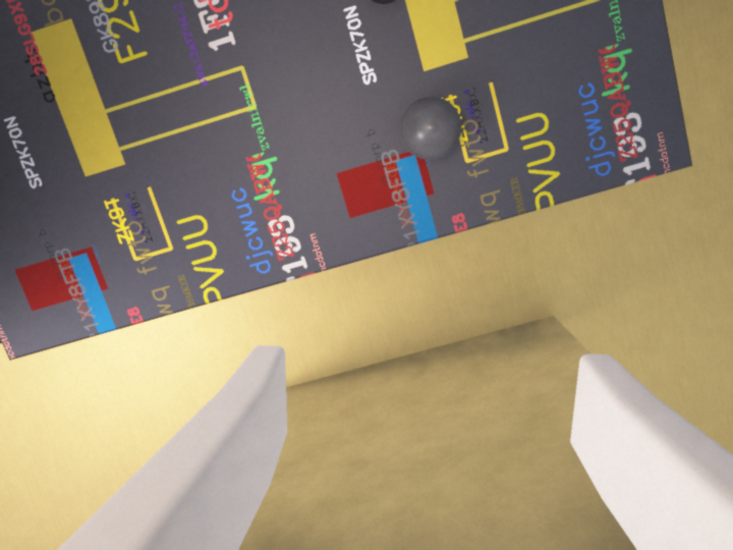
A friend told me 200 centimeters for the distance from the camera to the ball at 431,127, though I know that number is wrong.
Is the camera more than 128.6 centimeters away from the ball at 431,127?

No.

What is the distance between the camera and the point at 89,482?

126.3 centimeters.

